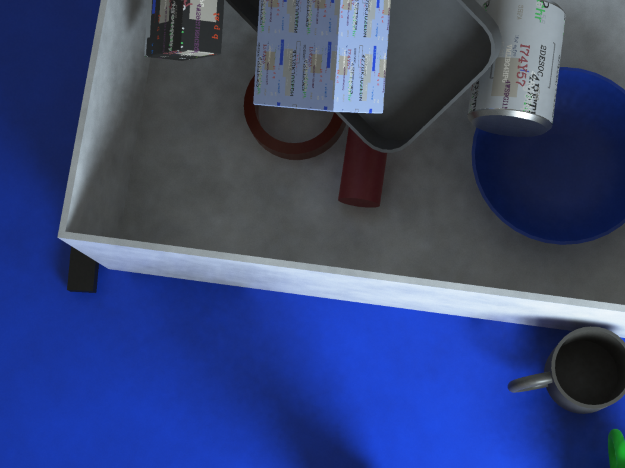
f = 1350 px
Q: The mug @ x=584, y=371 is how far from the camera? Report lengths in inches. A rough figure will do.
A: 48
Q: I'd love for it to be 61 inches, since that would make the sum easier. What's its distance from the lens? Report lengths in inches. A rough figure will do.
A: 48
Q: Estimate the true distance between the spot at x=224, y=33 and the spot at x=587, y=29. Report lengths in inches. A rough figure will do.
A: 14
